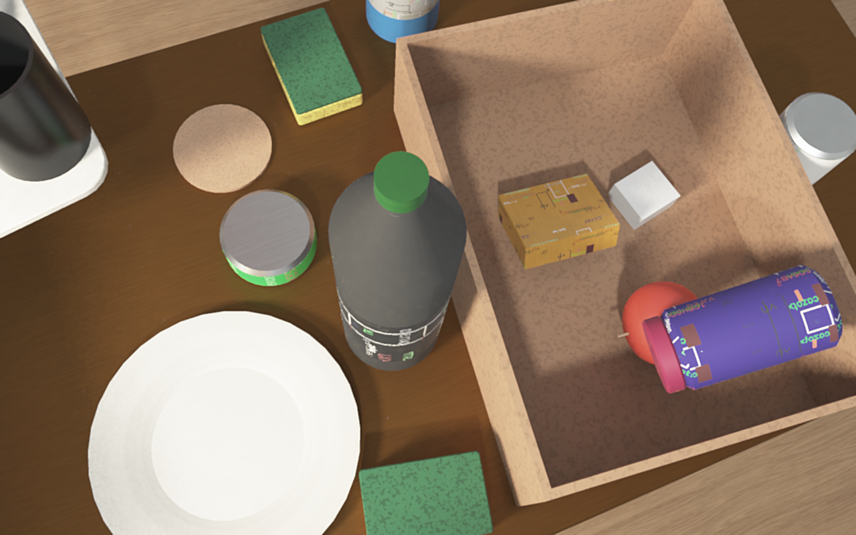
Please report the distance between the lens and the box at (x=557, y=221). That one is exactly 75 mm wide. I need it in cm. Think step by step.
True span = 7.5 cm, as given
Opposite edges: (507, 233), (609, 207)
Apparent span = sqrt((609 - 507)^2 + (233 - 207)^2) = 105 px
Focal length: about 770 px
Depth = focal length * true span / apparent span = 770 * 7.5 / 105 = 55.0 cm
